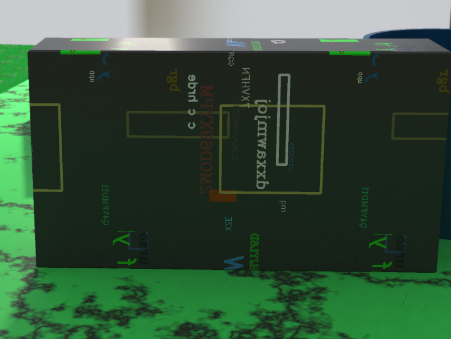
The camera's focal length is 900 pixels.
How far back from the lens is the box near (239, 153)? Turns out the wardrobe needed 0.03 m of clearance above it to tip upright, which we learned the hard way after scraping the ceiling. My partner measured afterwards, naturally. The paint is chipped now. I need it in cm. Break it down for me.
True size: about 9.9 cm
Edges: (237, 269), (240, 38)
Size in pixels = sqrt((240 - 237)^2 + (269 - 38)^2) = 231 px
Depth = focal length * true size / size in pixels = 900 * 9.9 / 231 = 38.6 cm
